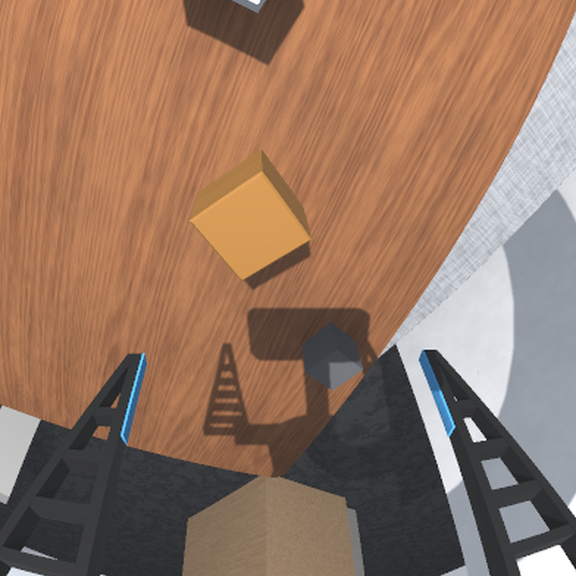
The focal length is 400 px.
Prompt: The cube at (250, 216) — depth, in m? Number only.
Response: 0.185

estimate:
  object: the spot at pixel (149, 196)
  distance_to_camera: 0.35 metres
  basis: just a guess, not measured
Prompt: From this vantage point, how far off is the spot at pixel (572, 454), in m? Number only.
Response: 0.407

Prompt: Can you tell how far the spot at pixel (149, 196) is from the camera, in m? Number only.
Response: 0.218

